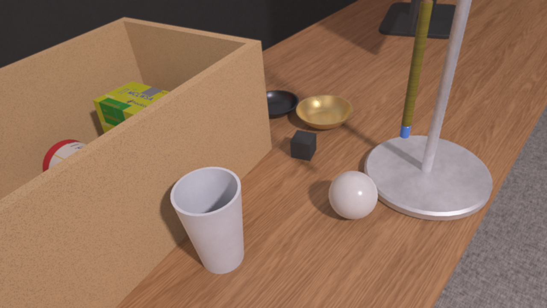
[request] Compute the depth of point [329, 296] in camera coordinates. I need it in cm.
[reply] 37.7
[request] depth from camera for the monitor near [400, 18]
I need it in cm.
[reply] 93.1
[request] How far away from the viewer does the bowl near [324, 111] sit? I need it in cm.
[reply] 63.7
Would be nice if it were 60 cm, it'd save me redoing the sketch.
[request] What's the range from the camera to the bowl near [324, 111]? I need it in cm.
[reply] 63.7
